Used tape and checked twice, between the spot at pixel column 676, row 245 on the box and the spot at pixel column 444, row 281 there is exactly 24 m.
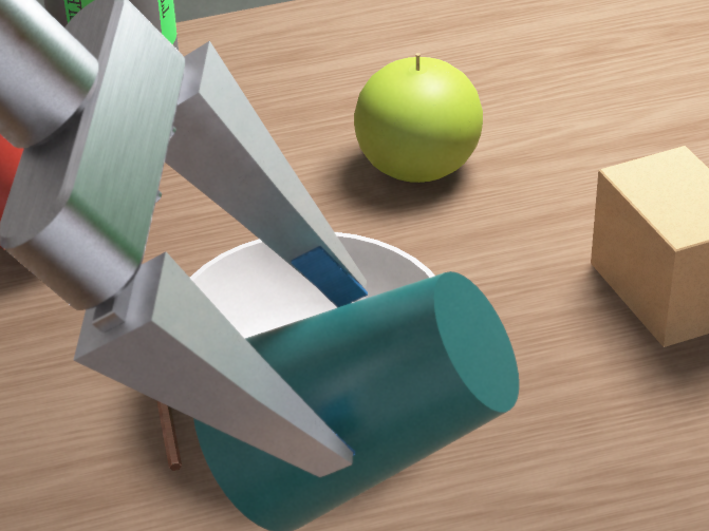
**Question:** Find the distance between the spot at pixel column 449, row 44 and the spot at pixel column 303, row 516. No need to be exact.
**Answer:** 52 cm

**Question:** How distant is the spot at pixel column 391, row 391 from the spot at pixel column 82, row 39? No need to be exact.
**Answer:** 17 cm

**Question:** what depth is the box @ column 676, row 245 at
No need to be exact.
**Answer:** 81 cm

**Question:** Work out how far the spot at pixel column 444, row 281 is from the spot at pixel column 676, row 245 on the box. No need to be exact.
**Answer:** It looks closer to 24 cm, so I'd double-check that 24 m.

